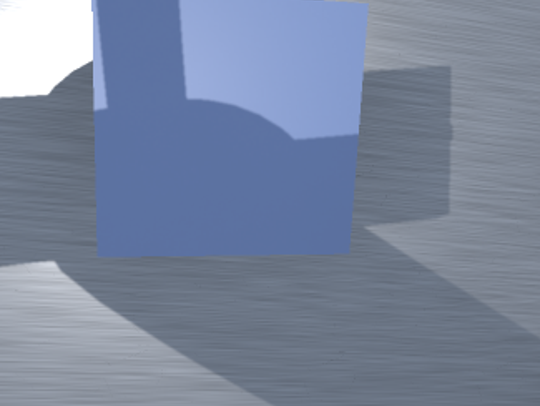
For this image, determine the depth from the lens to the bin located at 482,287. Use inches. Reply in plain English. The bin located at 482,287 sits about 9 inches away.
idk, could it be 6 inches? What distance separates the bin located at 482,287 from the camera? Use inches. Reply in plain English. Maybe 9 inches.
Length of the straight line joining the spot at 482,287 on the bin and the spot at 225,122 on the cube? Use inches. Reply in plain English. ~5 inches
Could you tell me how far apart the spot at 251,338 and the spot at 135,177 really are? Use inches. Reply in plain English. About 4 inches.
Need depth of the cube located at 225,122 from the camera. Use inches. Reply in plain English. Maybe 6 inches.
